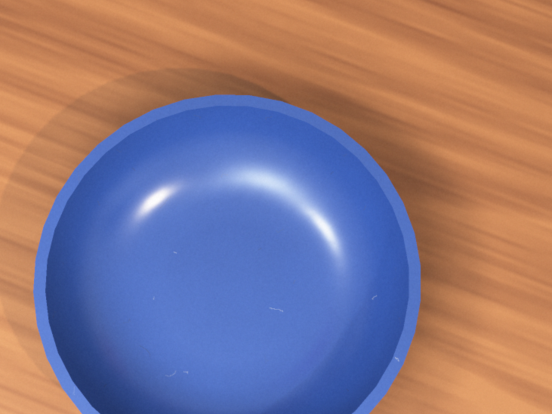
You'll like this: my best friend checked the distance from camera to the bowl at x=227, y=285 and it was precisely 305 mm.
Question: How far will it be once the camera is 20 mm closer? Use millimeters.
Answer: 285

